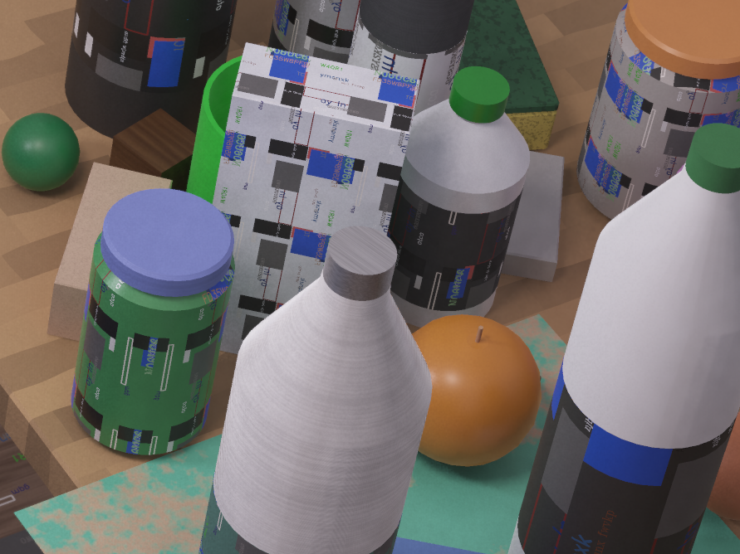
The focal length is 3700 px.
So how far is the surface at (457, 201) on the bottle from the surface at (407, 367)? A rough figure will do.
roughly 0.3m
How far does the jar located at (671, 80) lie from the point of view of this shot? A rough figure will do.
roughly 2m
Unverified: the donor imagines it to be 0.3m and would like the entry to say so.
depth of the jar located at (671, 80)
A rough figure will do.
roughly 2m
